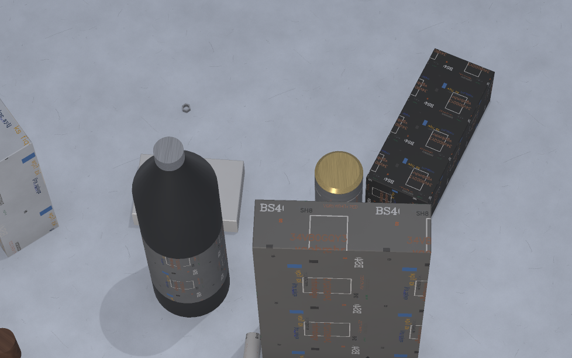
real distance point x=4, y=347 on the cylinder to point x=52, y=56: 40 centimeters
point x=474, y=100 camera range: 193 centimeters
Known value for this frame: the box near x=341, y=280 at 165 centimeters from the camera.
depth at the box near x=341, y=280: 165 centimeters
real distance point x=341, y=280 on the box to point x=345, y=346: 17 centimeters
